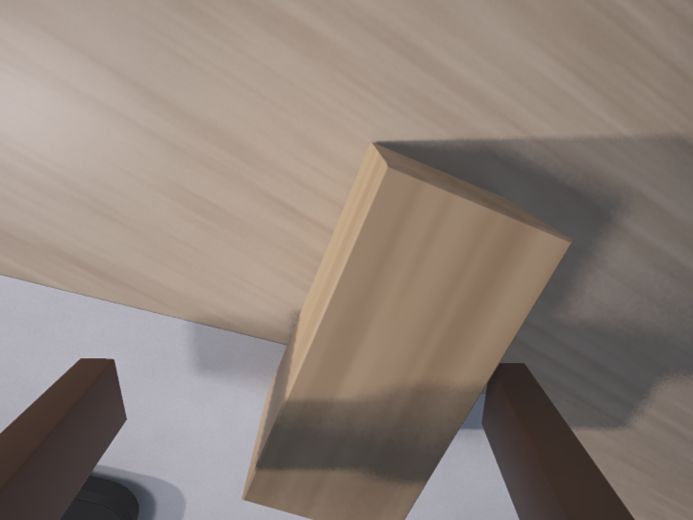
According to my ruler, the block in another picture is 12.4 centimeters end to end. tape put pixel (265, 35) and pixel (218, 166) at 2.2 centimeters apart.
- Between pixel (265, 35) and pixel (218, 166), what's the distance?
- 2.2 centimeters.
